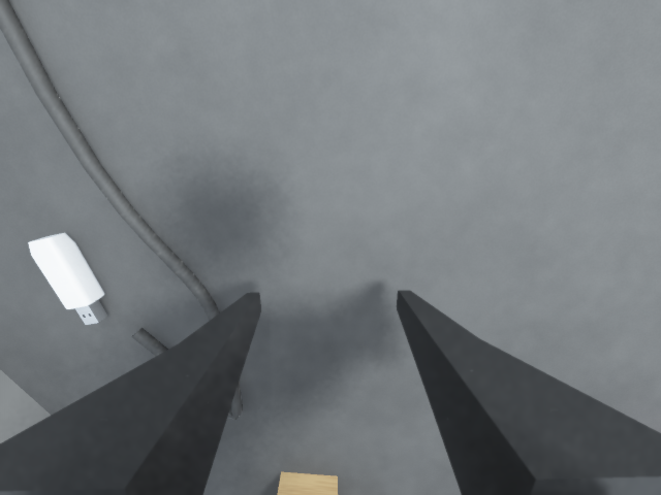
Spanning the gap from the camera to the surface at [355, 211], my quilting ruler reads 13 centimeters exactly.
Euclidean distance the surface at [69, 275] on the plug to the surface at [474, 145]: 20.3 centimeters
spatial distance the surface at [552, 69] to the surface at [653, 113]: 4.9 centimeters
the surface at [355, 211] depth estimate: 13 centimeters
